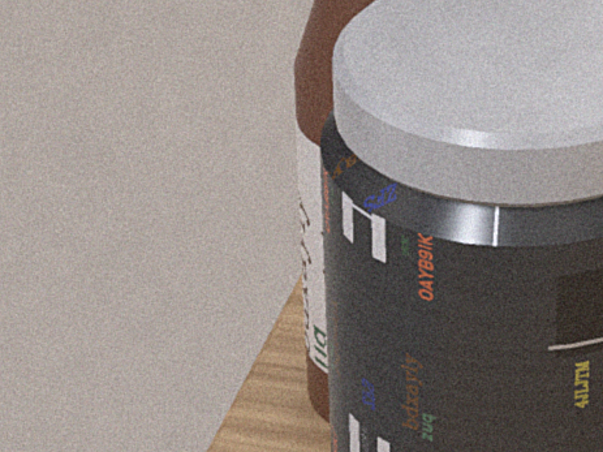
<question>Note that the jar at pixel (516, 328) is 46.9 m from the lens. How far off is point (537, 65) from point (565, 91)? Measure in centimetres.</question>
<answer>Around 1.1 centimetres</answer>
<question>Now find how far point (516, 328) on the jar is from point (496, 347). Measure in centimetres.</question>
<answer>Around 0.5 centimetres</answer>
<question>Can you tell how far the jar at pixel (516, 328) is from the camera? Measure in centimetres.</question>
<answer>I think there's been a mix-up: it looks like 46.9 centimetres, not 46.9 m.</answer>
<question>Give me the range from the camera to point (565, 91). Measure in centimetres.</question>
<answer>Around 46.4 centimetres</answer>
